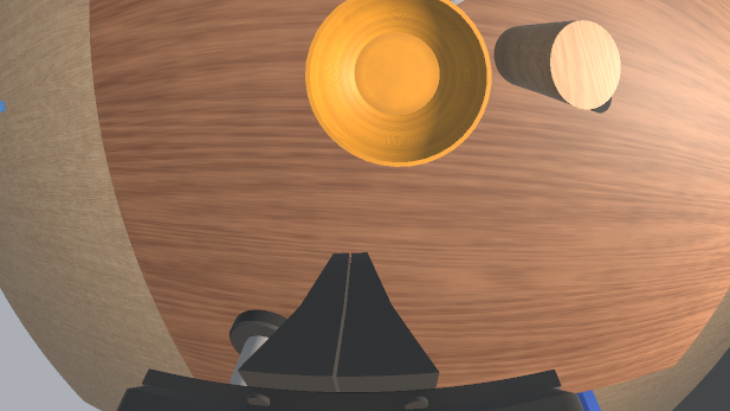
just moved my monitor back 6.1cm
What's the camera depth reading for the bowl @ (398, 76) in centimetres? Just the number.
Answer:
21.4
